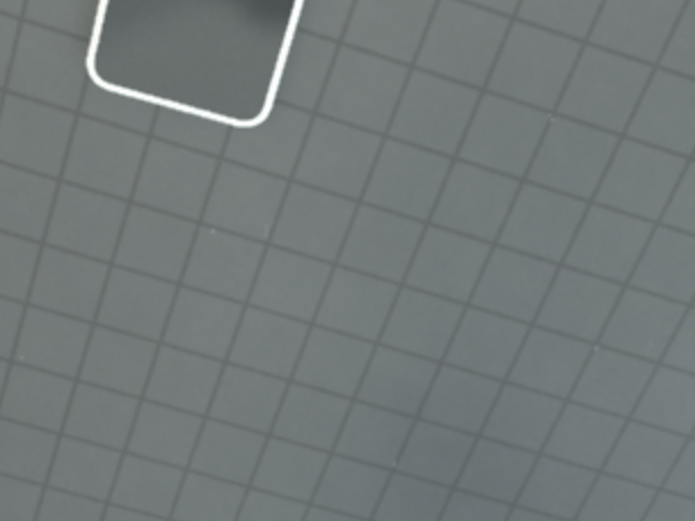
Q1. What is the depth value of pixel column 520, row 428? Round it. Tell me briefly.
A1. 45 centimetres, roughly.

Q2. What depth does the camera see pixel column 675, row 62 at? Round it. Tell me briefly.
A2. Around 38 centimetres.

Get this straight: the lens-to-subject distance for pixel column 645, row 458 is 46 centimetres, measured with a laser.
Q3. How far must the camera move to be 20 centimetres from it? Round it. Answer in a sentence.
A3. It works out to 26 centimetres.

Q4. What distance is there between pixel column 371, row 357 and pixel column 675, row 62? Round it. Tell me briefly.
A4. 17 centimetres

